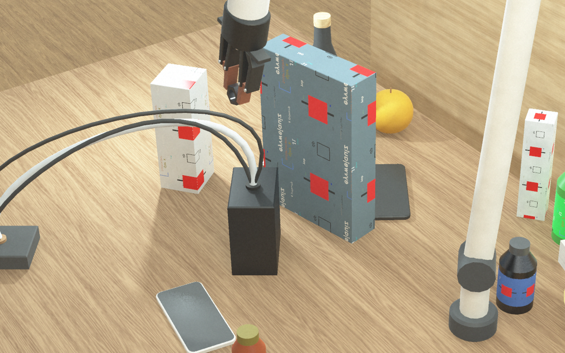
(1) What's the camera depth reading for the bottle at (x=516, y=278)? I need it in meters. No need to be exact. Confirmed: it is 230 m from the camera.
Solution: It looks closer to 1.8 m, so I'd double-check that 230 m.
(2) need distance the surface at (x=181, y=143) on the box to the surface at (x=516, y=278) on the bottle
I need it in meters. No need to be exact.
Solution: 0.6 m
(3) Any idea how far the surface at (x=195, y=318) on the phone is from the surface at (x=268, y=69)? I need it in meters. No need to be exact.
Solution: 0.4 m
